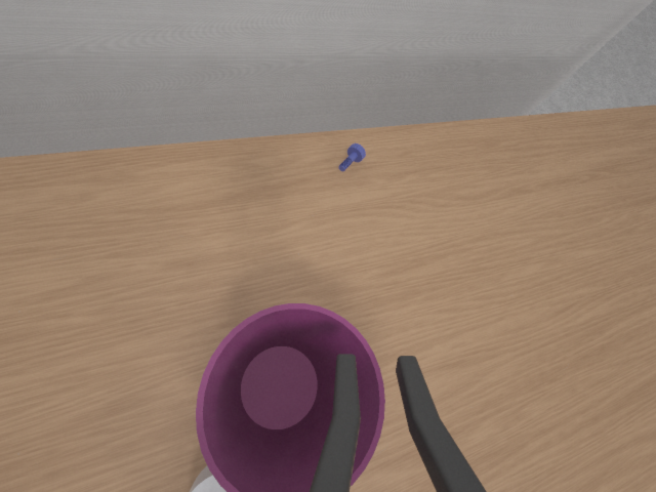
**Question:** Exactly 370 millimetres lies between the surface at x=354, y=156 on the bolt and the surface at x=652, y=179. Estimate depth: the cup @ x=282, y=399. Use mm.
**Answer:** That's 186 millimetres.

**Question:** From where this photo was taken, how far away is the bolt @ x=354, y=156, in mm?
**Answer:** That's 256 millimetres.

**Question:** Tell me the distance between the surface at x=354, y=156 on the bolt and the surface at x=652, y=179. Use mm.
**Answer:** It's 370 millimetres.

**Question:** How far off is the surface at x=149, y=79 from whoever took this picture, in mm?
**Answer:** It's 412 millimetres away.

